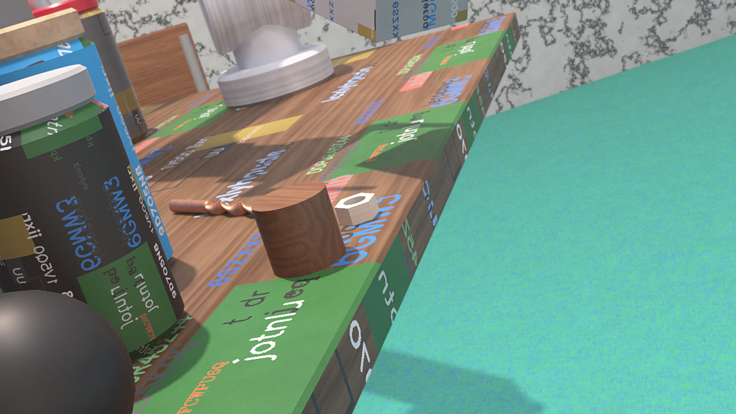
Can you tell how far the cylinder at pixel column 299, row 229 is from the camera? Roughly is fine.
42 cm from the camera.

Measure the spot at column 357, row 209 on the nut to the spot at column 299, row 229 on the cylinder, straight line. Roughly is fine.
That's roughly 6 cm.

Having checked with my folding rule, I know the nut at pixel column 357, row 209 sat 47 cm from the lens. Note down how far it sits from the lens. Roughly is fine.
That's 47 cm.

